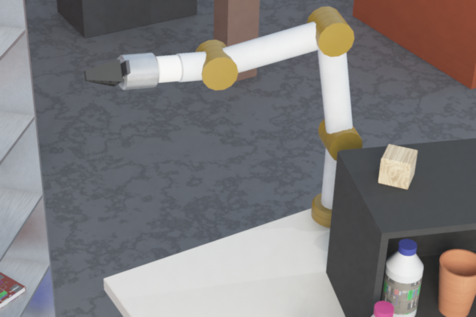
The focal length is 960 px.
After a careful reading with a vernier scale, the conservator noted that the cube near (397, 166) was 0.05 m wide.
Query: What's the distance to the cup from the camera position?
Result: 1.49 m
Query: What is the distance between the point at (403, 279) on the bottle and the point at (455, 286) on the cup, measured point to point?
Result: 0.08 m
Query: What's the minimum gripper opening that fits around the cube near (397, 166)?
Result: 0.05 m
